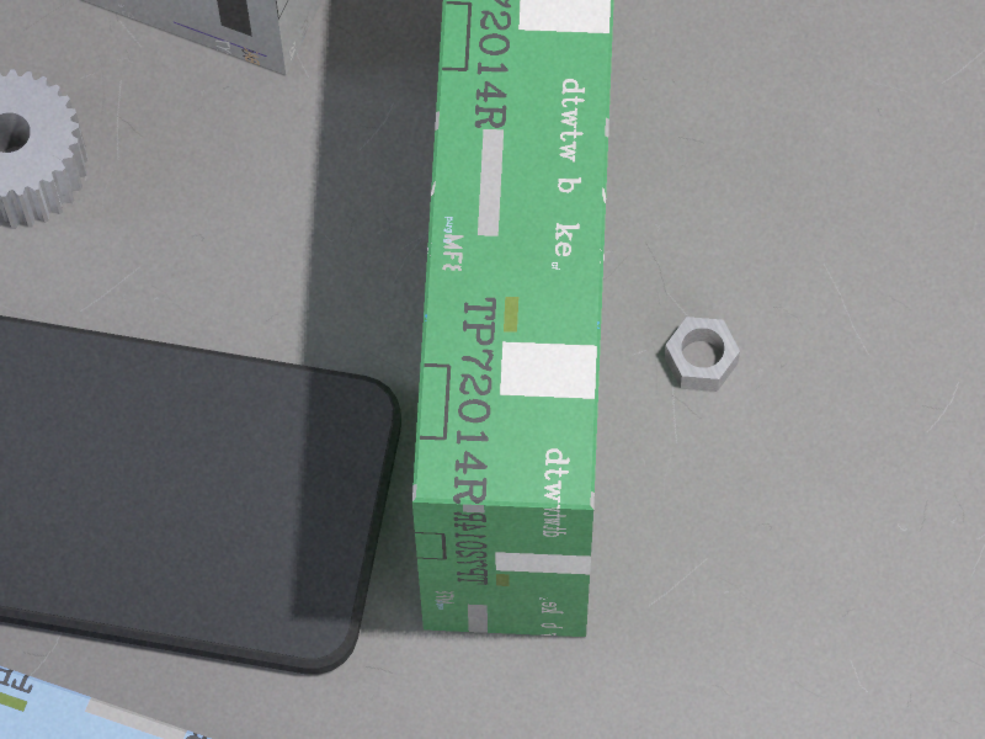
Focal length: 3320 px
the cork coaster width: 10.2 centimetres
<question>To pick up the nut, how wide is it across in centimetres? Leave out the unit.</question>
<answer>1.8</answer>
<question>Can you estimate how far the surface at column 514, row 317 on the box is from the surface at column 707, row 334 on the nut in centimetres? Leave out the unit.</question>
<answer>10.5</answer>
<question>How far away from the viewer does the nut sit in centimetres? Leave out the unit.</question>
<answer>83</answer>
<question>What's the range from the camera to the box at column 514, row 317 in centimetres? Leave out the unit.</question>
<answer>73.7</answer>
